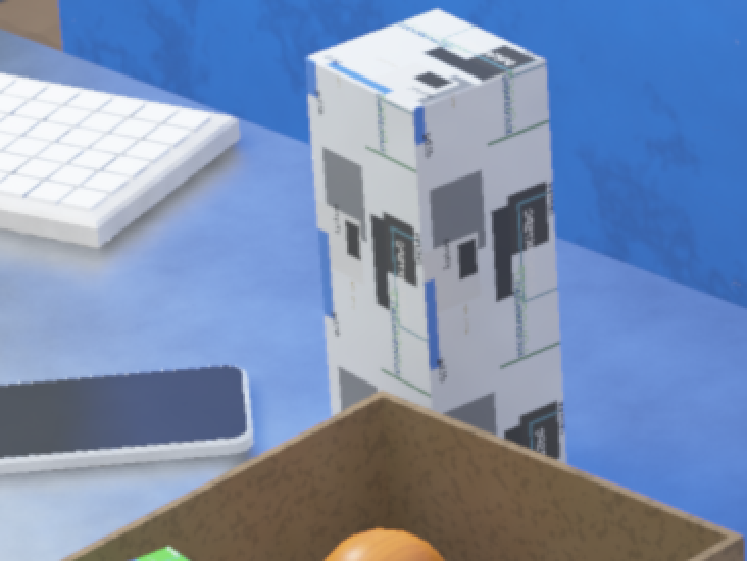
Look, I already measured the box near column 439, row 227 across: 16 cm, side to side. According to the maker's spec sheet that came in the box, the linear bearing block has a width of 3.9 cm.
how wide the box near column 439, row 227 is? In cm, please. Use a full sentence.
The box near column 439, row 227 has a width of 16 cm.
